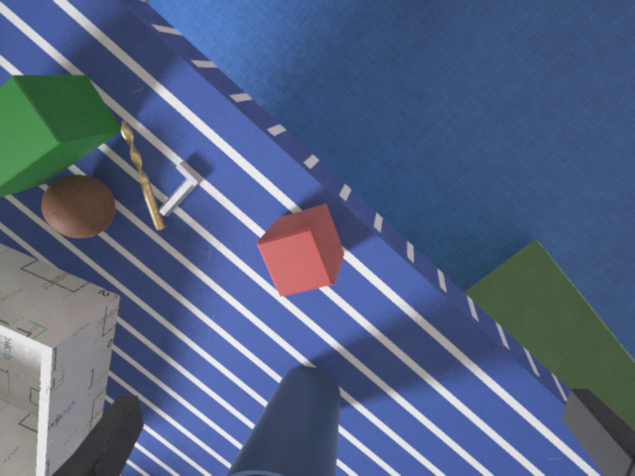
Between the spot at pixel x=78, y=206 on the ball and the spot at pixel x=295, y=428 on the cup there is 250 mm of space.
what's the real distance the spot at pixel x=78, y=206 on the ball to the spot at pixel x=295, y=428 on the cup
250 mm
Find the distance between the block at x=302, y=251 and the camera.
280 mm
